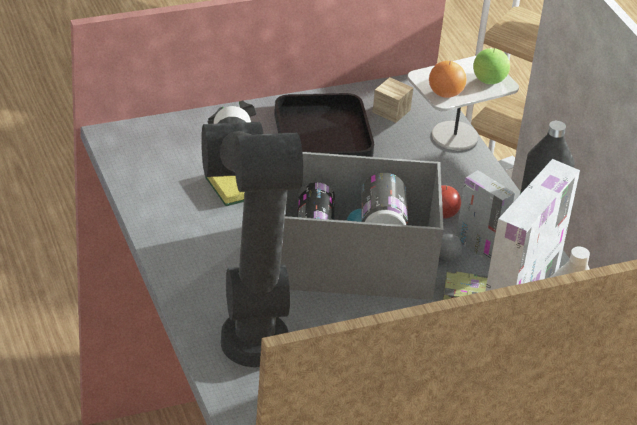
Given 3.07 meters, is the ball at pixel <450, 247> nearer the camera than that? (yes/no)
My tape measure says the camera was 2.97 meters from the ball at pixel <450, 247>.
yes
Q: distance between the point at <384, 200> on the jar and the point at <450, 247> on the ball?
0.18 meters
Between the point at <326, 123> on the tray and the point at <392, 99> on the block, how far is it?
0.14 meters
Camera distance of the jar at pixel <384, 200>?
2.87 meters
